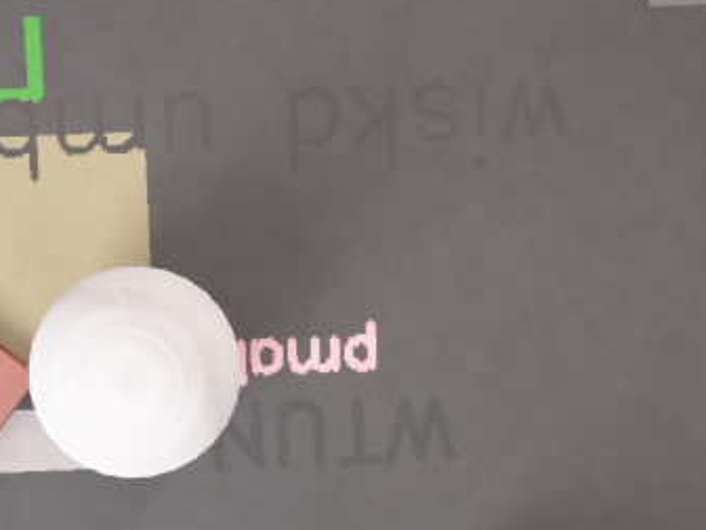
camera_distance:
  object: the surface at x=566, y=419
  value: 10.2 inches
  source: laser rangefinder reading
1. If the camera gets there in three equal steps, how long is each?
3.4 inches
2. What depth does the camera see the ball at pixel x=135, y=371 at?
7.3 inches
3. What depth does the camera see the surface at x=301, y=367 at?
9.7 inches
